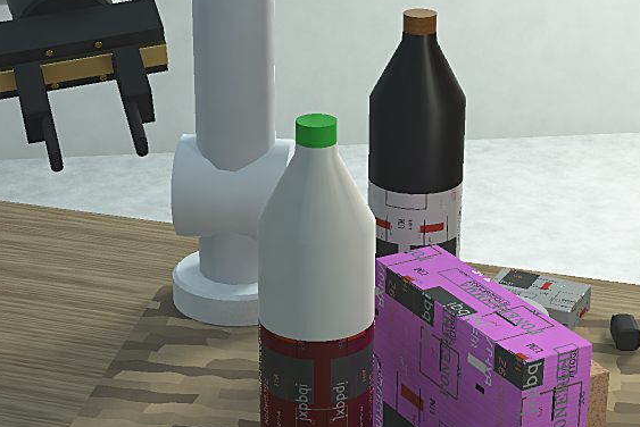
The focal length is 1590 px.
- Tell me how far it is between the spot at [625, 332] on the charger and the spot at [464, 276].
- 11 in
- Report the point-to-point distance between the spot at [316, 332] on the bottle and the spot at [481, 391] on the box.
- 5.3 in
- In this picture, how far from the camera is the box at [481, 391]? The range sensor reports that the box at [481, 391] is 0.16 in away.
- About 46.8 in, going by the photo. Is 0.16 in a typo?
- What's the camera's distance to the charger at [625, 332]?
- 58.3 in
